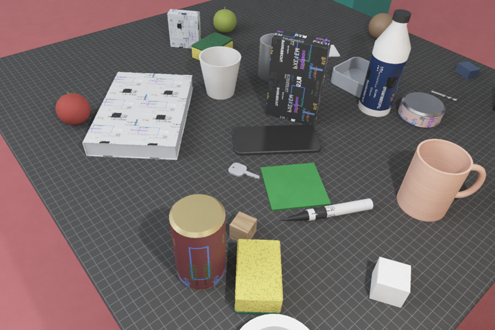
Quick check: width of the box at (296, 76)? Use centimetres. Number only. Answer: 10
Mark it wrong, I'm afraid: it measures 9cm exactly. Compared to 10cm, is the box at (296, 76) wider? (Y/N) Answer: N
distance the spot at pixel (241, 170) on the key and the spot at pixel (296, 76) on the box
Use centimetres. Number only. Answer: 18
